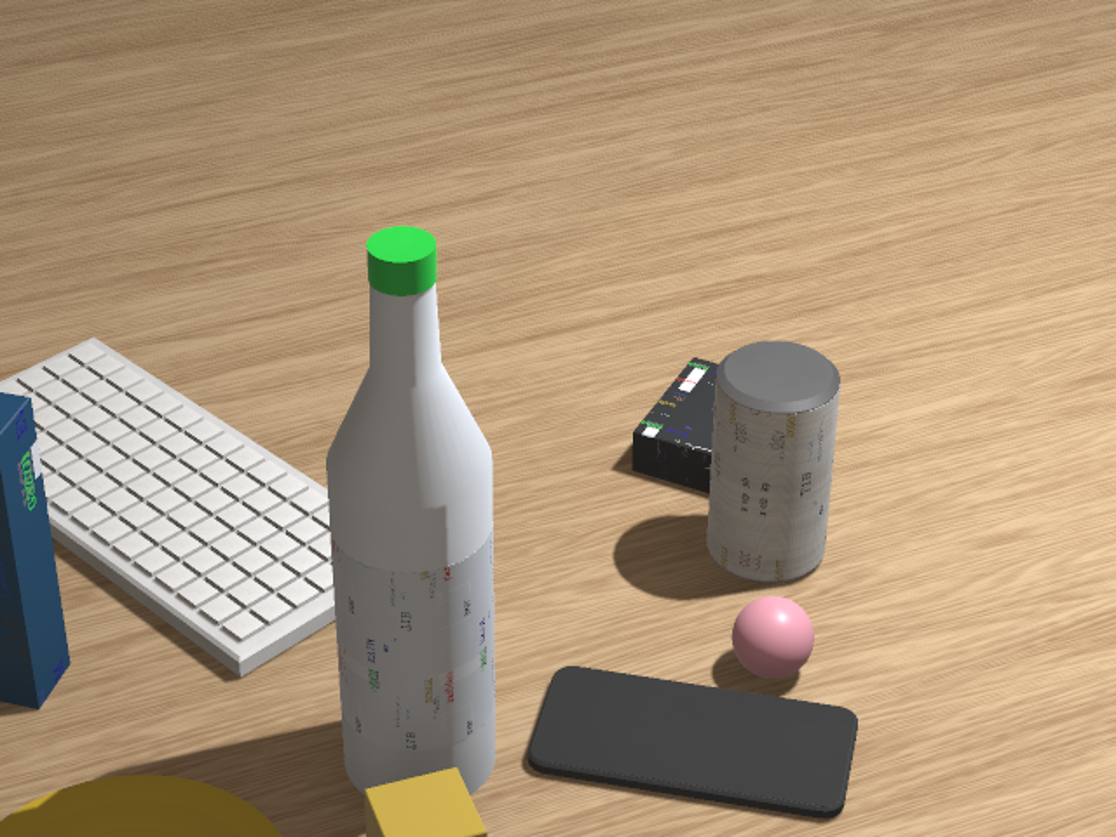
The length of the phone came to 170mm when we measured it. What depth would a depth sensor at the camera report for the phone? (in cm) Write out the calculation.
True span = 17.0 cm (as stated)
Edge pixels: (539, 715), (849, 765)
Apparent span = sqrt((849 - 539)^2 + (765 - 715)^2) = 314 px
Focal length: about 2390 px
Distance = focal length * true span / apparent span = 2390 * 17.0 / 314 = 129.4 cm
